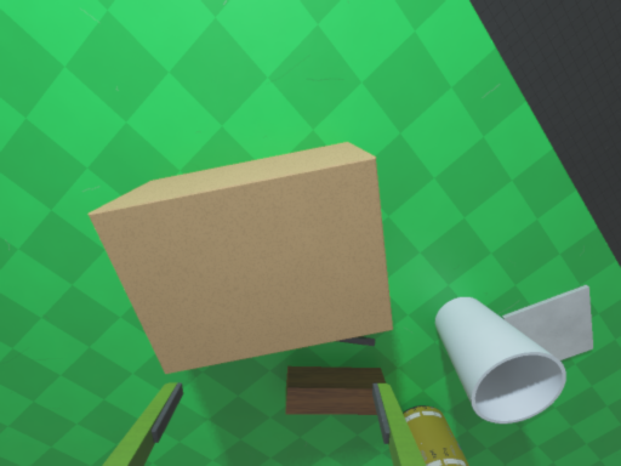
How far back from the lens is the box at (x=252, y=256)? 0.196 meters.
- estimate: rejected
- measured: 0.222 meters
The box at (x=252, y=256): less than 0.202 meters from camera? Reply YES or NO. NO.
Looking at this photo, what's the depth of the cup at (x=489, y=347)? That's 0.291 meters.
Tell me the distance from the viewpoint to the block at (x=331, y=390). Depth: 0.371 meters.
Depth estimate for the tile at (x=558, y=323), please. The depth is 0.395 meters.
